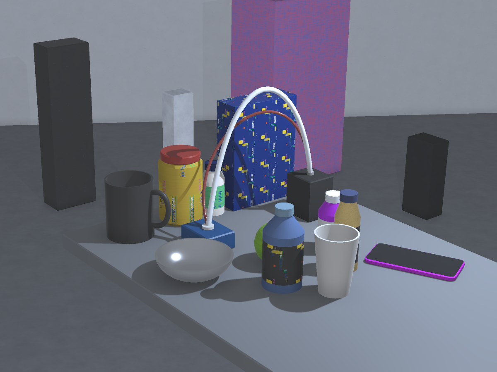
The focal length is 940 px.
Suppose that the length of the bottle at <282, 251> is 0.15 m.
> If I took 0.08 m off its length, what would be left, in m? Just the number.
0.07
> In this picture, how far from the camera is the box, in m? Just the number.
1.84
